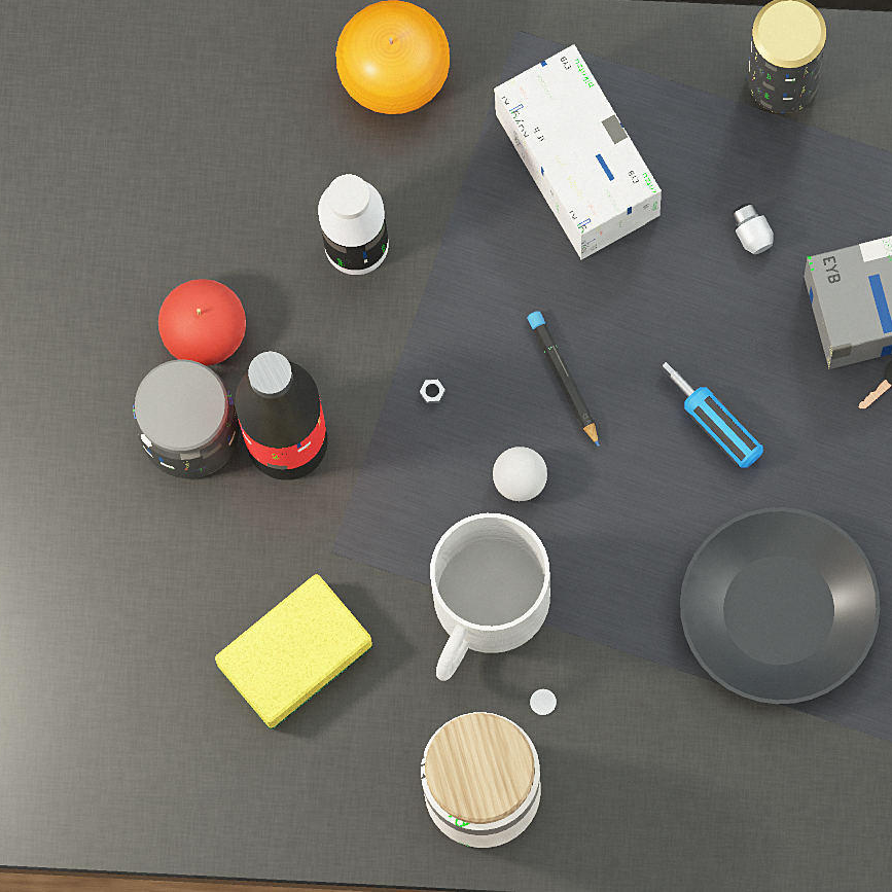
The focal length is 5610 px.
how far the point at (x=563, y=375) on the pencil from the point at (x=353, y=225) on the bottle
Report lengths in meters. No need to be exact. My estimate is 0.2 metres.
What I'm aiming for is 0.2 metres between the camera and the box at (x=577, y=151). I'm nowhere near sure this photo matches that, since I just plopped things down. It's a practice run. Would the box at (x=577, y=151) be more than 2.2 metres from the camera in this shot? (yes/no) yes
